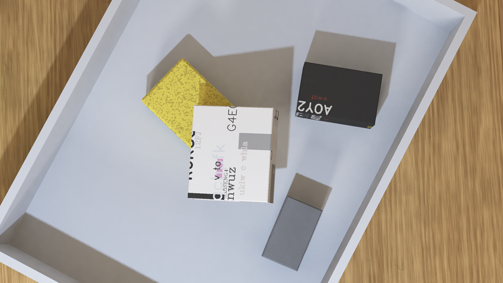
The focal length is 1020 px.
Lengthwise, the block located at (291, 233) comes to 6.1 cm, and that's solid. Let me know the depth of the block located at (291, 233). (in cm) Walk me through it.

True size ~ 6.1 cm (your figure)
Edge pixels: (279, 263), (304, 202)
Apparent size = sqrt((304 - 279)**2 + (263 - 202)**2) = 66 px
Distance = focal length * true size / apparent size = 1020 * 6.1 / 66 = 94.3 cm
